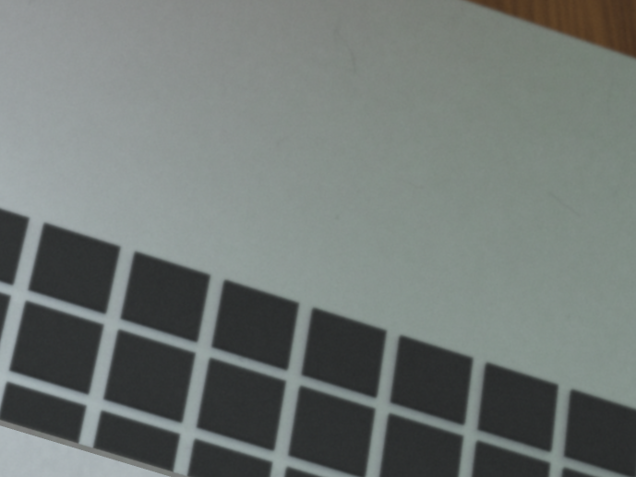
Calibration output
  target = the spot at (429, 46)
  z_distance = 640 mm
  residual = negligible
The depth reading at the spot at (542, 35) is 653 mm.
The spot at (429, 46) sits 640 mm from the camera.
